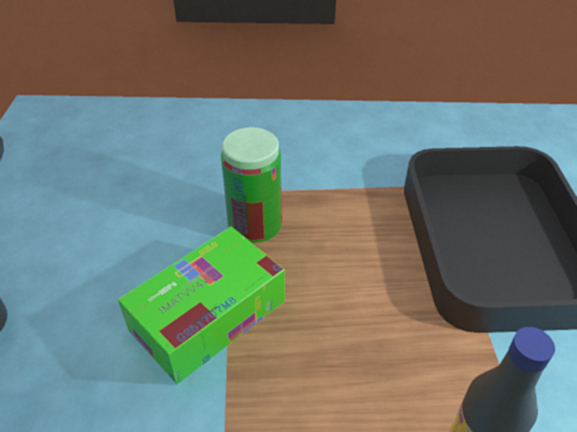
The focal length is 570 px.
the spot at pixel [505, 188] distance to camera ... 89.9cm.
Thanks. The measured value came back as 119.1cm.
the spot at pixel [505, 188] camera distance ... 119.1cm.
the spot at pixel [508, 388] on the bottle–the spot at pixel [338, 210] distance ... 59.3cm.
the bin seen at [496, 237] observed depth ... 109.2cm.
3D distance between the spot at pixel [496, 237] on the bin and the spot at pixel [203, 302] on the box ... 57.9cm.
